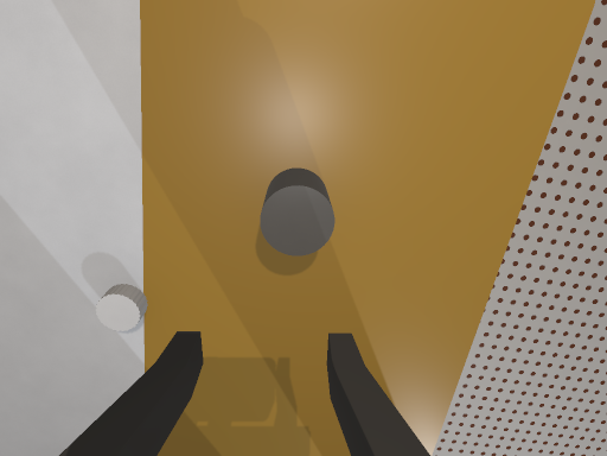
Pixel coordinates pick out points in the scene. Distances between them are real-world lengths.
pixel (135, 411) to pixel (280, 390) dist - 27 centimetres.
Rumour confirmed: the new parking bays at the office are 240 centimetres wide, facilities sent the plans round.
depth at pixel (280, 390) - 34.2 centimetres.
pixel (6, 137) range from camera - 25.8 centimetres.
